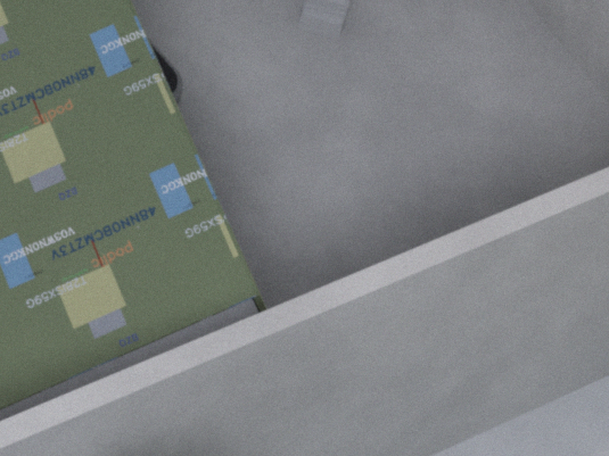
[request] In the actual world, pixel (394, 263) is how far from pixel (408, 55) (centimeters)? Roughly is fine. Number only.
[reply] 21
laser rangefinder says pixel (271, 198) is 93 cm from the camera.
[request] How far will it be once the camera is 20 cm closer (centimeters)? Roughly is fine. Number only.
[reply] 73
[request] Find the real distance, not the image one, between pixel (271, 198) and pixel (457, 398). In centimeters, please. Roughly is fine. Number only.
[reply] 11
